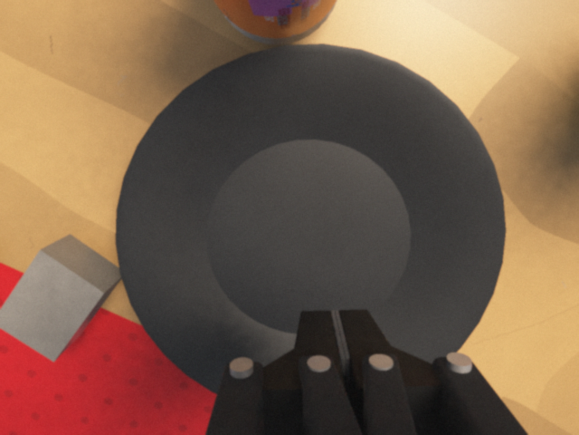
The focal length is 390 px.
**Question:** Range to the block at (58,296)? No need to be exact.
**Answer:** About 17 centimetres

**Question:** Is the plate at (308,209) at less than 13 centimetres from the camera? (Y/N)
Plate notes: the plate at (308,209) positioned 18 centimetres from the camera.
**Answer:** N

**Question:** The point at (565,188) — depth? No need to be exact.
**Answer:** About 18 centimetres

